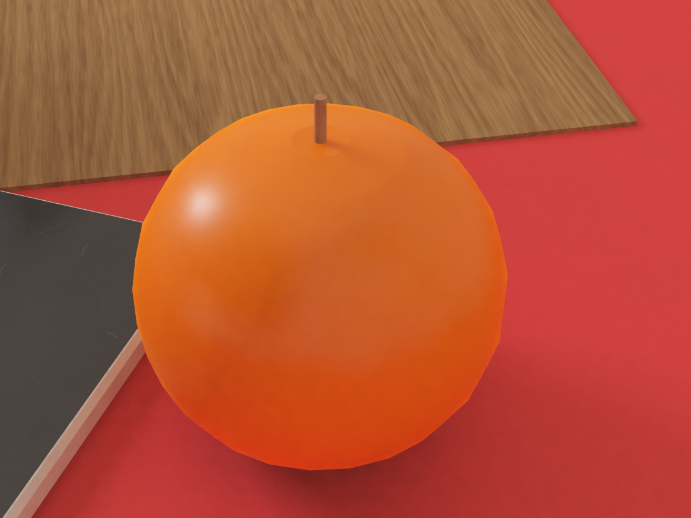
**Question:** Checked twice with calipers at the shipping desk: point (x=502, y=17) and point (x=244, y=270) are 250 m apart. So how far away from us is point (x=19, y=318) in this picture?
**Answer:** 298 mm.

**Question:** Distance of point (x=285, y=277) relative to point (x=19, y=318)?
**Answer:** 104 mm.

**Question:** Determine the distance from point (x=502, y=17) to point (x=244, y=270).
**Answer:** I think there's been a mix-up: it looks like 250 mm, not 250 m.

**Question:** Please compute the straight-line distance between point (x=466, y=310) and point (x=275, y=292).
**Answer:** 40 mm.

